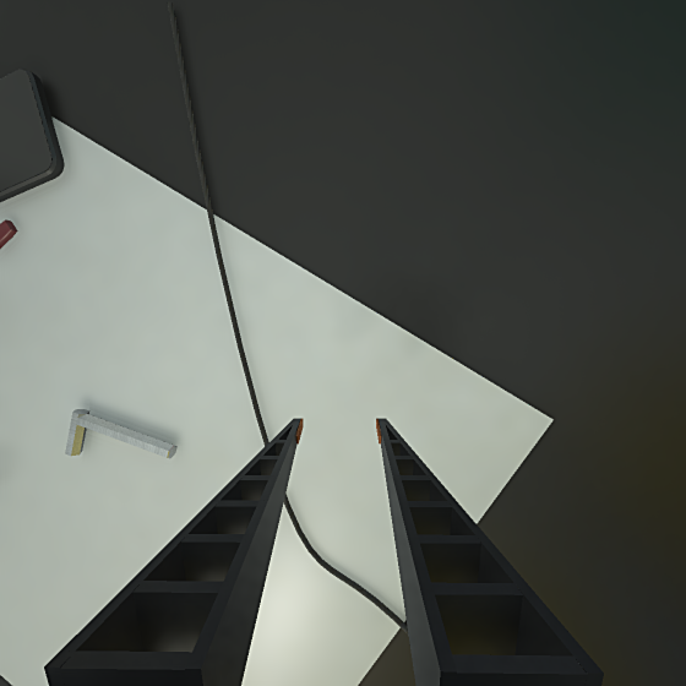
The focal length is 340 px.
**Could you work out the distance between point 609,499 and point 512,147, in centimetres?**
19.9 centimetres

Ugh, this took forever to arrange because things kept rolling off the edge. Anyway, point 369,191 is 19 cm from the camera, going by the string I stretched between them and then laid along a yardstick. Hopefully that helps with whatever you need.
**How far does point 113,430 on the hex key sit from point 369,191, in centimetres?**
21.4 centimetres

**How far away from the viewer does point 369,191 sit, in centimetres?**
19 centimetres

